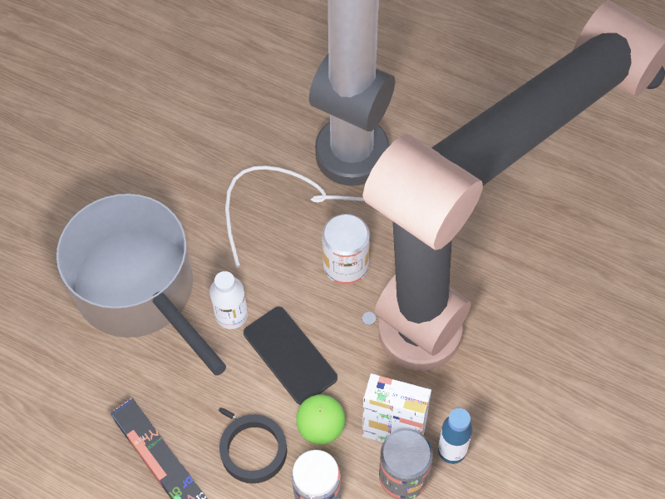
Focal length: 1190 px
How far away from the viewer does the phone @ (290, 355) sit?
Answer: 1.9 m
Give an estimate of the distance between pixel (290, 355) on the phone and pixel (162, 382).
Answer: 0.2 m
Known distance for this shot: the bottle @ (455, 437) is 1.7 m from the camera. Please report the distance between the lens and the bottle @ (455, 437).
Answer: 1.7 m
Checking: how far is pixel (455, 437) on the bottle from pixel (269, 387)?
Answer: 0.3 m
